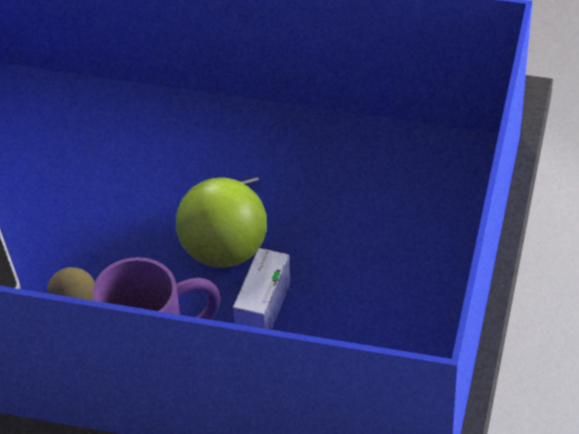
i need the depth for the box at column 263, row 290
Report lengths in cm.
The scene depth at the box at column 263, row 290 is 152 centimeters.
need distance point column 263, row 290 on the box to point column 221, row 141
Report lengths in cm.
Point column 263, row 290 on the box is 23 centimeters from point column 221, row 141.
A string stretched from point column 263, row 290 on the box to point column 221, row 141 would measure 23 centimeters.
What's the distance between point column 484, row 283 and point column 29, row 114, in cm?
The segment joining point column 484, row 283 and point column 29, row 114 has a length of 52 centimeters.
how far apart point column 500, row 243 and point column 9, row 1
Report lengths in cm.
In the real scene, point column 500, row 243 and point column 9, row 1 are separated by 54 centimeters, point to point.
